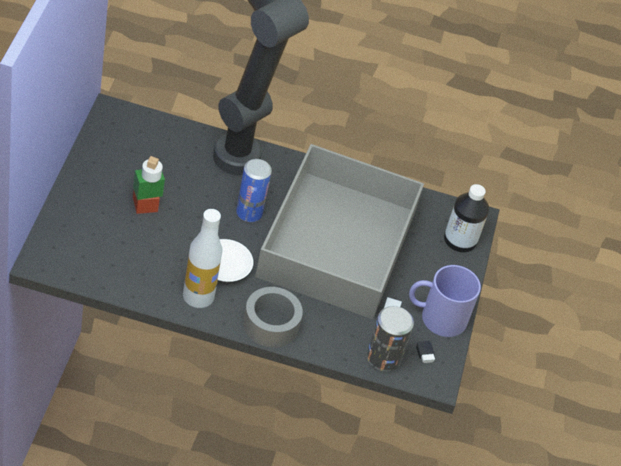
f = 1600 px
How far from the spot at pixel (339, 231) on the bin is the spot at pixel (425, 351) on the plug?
1.1ft

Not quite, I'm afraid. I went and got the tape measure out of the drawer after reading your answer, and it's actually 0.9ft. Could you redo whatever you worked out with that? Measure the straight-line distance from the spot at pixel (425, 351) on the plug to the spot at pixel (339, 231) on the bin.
0.9ft

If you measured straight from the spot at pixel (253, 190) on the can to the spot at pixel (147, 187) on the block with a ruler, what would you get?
0.6ft

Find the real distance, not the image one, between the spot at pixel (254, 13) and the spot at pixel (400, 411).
3.8ft

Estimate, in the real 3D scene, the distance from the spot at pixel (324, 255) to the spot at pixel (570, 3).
6.2ft

